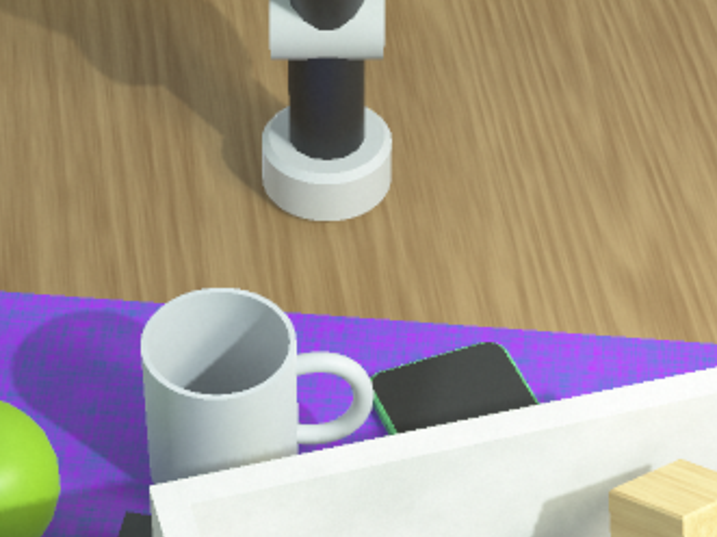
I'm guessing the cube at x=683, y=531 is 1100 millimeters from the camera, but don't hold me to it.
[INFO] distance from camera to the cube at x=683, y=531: 1004 millimeters
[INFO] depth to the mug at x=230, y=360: 1246 millimeters
